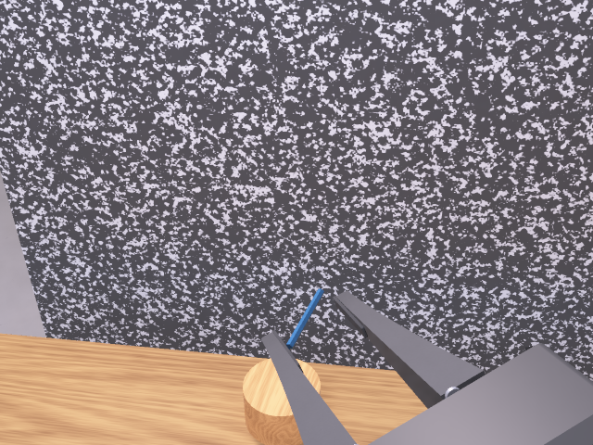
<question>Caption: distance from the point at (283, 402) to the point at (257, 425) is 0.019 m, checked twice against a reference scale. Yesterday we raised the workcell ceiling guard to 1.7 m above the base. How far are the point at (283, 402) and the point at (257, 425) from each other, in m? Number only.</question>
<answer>0.019</answer>
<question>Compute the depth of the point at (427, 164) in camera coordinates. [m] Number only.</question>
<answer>0.485</answer>
